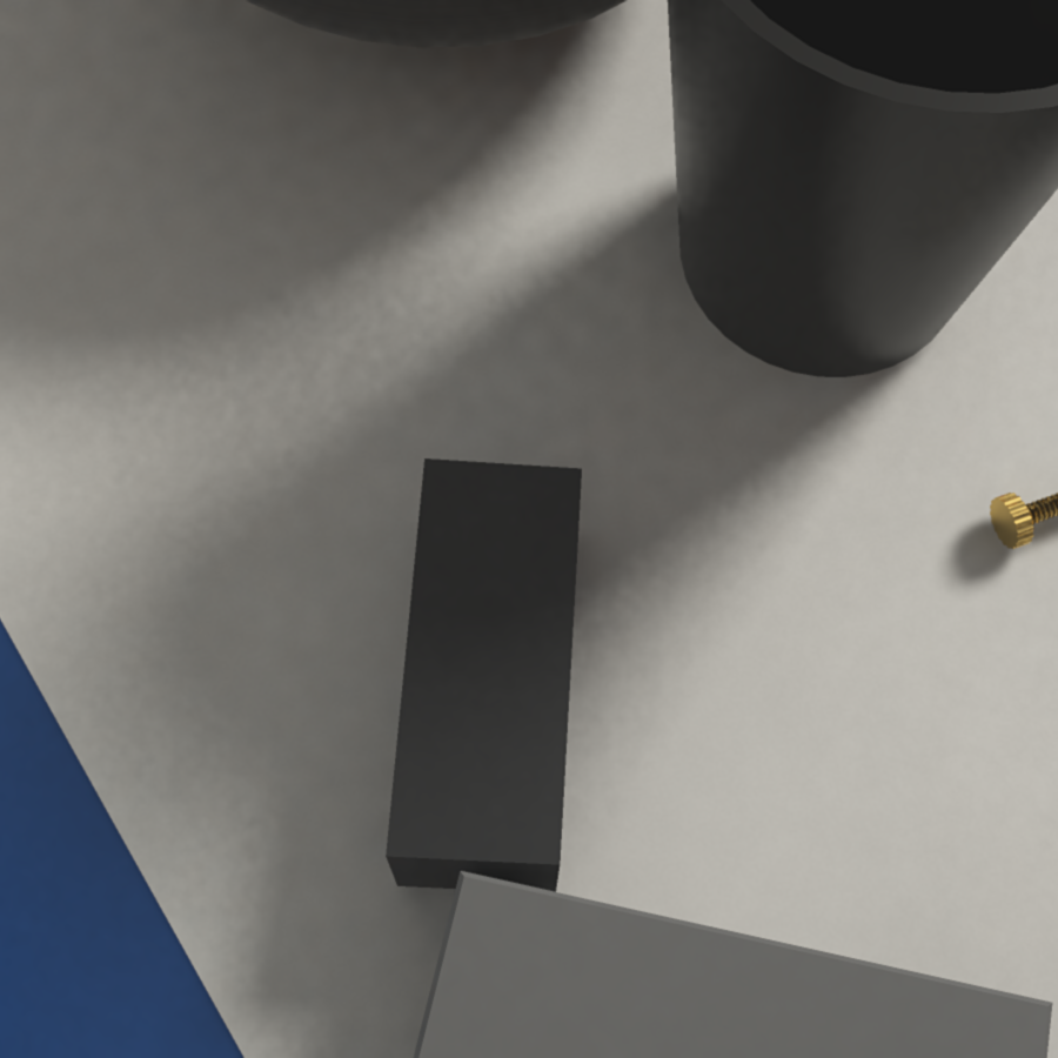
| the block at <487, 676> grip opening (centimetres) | 2.5 |
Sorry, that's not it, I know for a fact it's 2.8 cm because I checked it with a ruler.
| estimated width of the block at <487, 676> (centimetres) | 2.8 |
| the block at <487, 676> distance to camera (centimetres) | 26.8 |
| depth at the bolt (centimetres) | 30.8 |
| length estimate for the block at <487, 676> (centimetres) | 7.1 |
